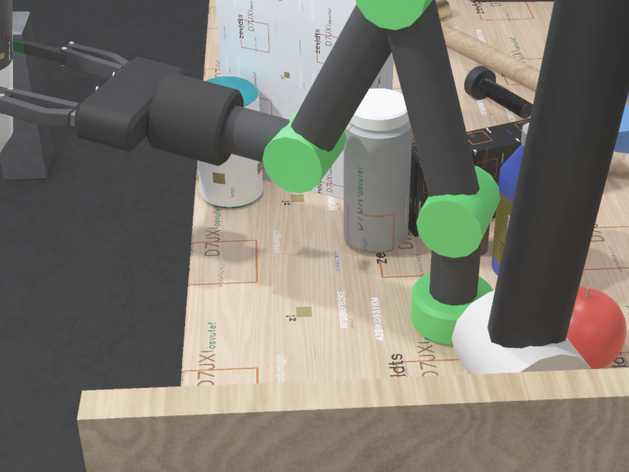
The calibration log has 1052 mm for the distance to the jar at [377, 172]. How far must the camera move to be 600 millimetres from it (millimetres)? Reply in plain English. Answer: It works out to 452 millimetres.
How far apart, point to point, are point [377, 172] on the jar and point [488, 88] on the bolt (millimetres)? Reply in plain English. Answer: I get 340 millimetres.
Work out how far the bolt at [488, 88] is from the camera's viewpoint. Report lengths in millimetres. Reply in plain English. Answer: It's 1337 millimetres away.
